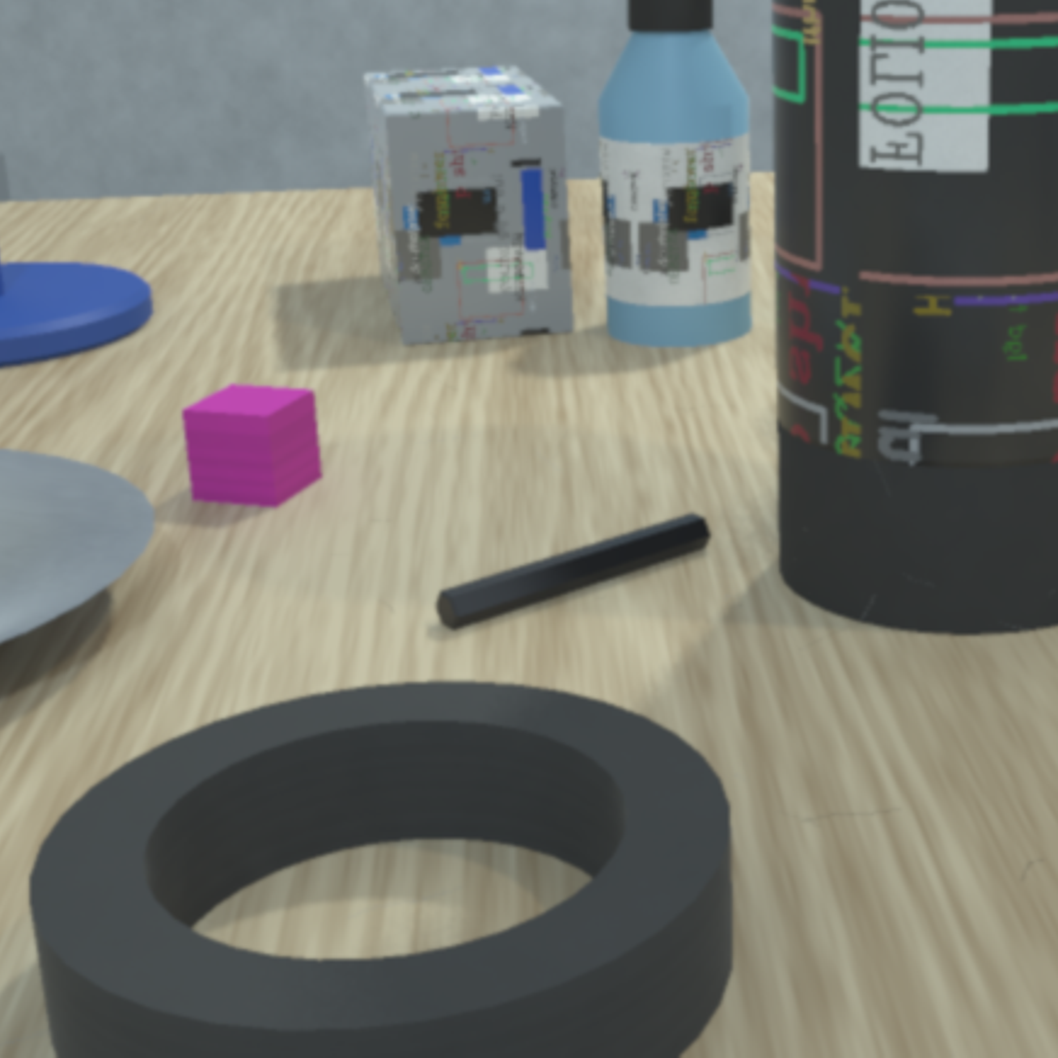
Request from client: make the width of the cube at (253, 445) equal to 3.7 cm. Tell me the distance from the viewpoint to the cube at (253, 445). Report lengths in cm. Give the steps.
True size ≈ 3.6 cm
Opposite edges: (188, 451), (318, 439)
Size in the image = √((318 − 188)² + (451 − 439)²) = 131 px
Focal length ≈ 1910 px
Depth = focal length × true size ÷ size in the image = 1910 × 3.6 ÷ 131 = 52.5 cm
